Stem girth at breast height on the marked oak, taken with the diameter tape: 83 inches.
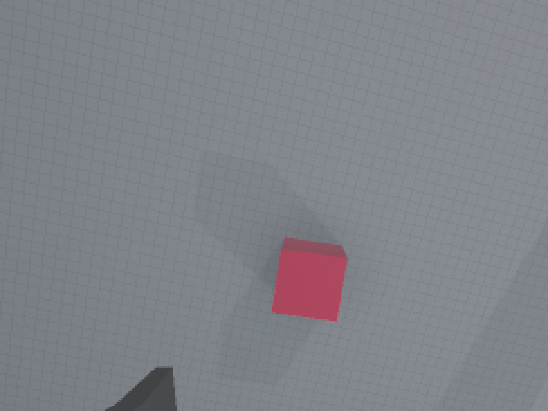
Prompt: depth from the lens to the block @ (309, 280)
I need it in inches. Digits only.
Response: 10.5

